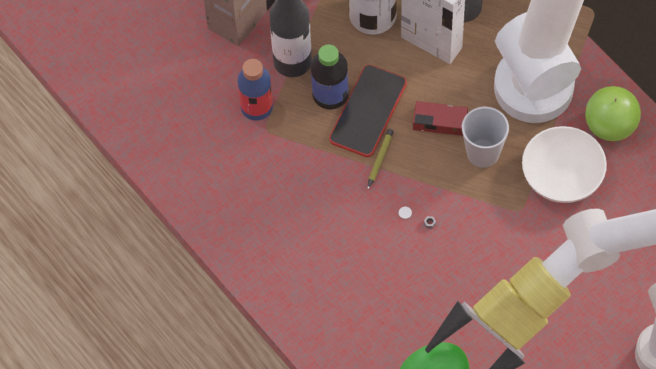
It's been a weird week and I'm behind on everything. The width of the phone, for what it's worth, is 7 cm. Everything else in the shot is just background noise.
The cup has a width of 6 cm.
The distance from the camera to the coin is 326 cm.
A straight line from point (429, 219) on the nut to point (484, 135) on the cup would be 16 cm long.
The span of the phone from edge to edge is 7 cm.
